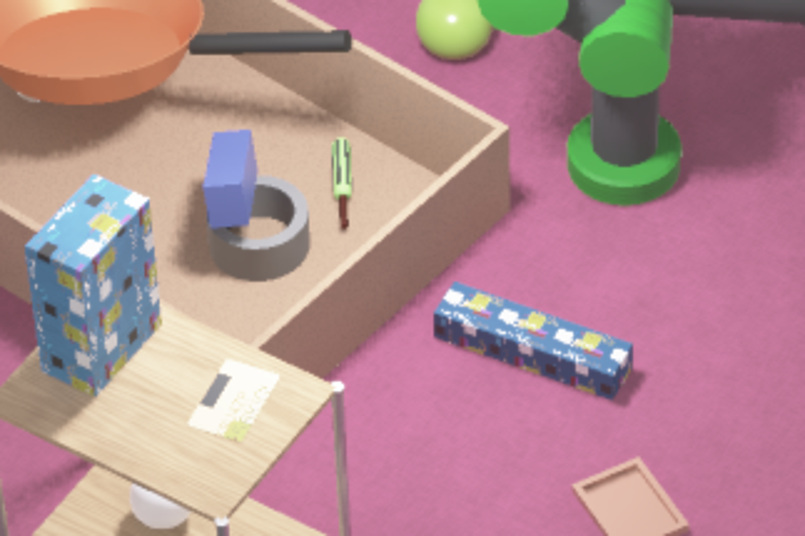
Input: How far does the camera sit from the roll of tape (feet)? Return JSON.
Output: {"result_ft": 13.5}
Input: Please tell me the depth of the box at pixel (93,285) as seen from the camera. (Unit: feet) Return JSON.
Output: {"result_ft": 12}
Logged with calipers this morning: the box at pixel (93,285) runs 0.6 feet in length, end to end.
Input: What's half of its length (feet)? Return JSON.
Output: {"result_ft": 0.3}
